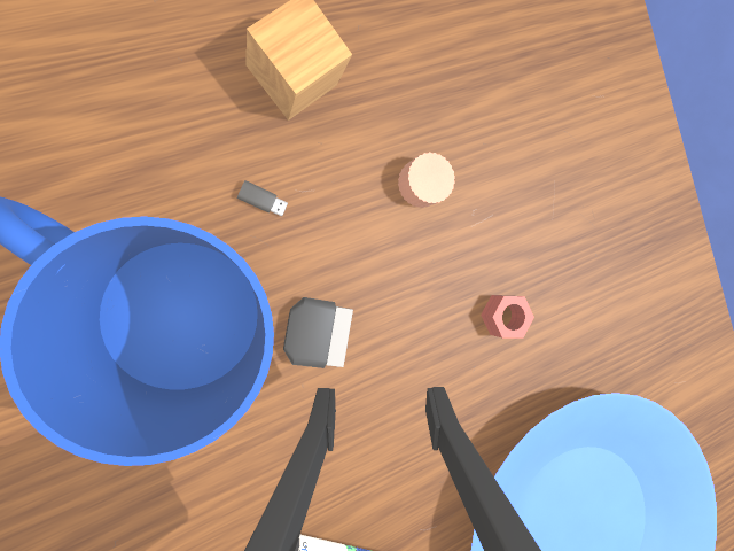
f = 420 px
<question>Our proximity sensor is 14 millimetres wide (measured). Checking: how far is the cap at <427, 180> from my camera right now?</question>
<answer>240 millimetres.</answer>
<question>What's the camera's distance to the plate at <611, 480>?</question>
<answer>295 millimetres.</answer>
